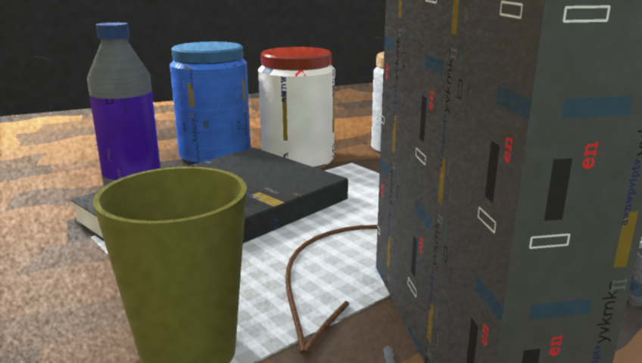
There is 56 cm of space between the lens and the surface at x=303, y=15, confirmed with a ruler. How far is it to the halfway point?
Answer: 28 cm
